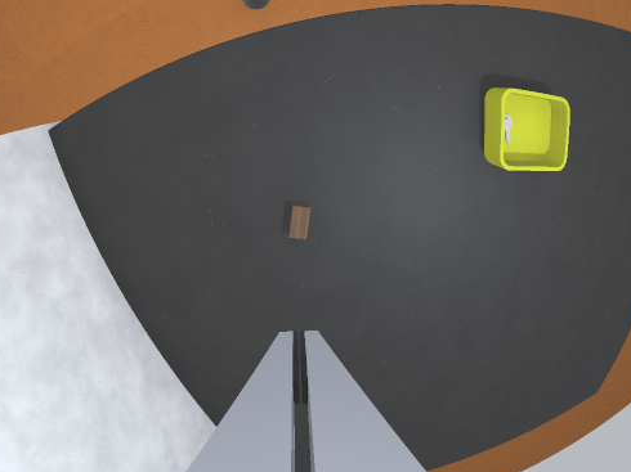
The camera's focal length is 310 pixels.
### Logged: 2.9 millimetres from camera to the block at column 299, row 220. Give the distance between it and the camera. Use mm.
2.9 millimetres can't be right. It looks like about 383 millimetres.

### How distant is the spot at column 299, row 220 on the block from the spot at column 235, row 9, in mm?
816 millimetres

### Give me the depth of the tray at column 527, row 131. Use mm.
366 millimetres

